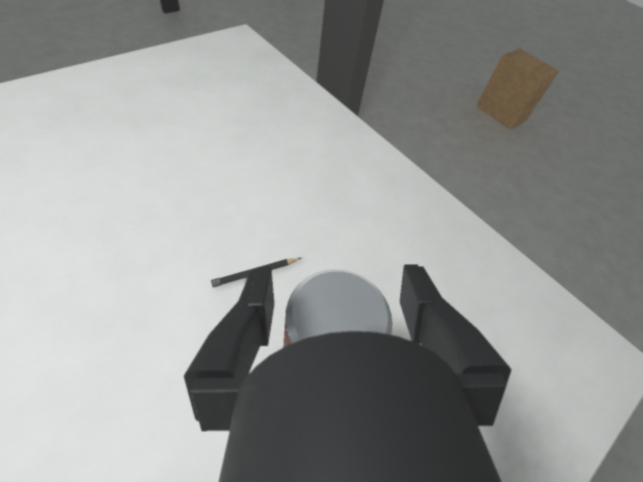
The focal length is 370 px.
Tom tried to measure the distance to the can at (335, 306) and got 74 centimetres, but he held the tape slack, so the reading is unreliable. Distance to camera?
22.3 centimetres
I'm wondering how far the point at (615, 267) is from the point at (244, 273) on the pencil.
173.5 centimetres
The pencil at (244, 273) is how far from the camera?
35.8 centimetres
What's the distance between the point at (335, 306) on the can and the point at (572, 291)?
154.8 centimetres
